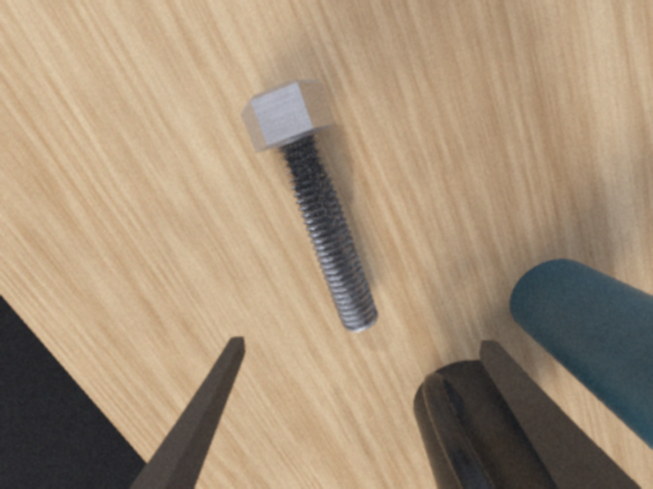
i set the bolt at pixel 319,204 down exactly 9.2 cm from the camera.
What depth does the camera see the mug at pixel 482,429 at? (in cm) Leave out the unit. 9.9
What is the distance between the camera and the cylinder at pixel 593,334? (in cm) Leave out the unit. 8.2
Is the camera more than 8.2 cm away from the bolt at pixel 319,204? Yep.
